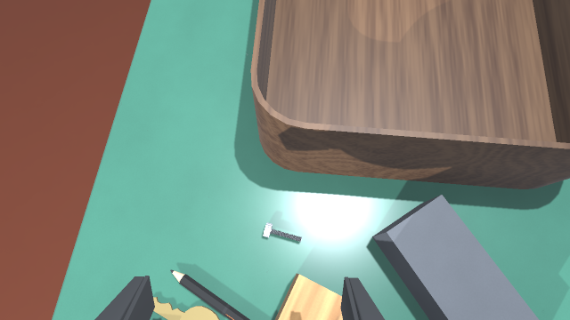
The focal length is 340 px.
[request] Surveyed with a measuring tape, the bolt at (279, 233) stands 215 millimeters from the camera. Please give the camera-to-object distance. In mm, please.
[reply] 215 millimeters
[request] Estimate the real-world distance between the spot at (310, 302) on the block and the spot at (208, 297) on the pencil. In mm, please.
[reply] 63 millimeters
